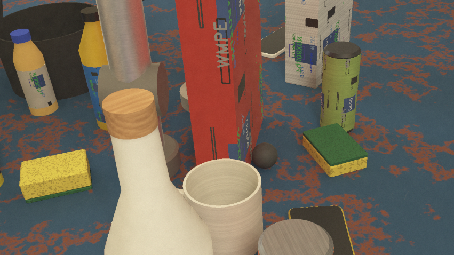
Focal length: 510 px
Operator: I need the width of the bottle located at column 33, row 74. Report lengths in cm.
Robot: 4.7 cm.
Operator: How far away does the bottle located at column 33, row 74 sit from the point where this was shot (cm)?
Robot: 85.5 cm.
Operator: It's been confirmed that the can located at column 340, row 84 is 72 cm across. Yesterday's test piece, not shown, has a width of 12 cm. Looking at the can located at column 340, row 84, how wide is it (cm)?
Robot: I think there's been a mix-up: it looks like 5.1 cm, not 72 cm.
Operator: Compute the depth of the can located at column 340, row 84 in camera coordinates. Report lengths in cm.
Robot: 73.8 cm.
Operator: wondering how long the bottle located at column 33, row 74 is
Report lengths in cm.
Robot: 14.8 cm.
